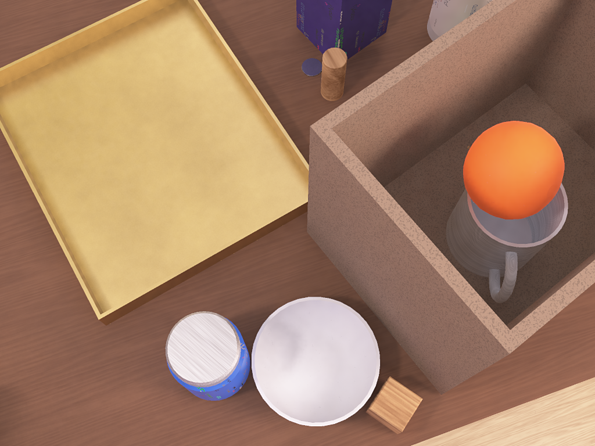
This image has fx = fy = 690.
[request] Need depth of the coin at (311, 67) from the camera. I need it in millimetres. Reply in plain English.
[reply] In camera coordinates, the coin at (311, 67) has a depth of 752 mm.
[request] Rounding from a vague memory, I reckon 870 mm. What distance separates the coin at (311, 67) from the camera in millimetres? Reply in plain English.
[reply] Along the camera's viewing axis, the coin at (311, 67) is 752 mm out.
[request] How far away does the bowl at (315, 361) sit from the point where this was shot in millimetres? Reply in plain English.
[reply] The bowl at (315, 361) has a depth from the camera of 640 mm.
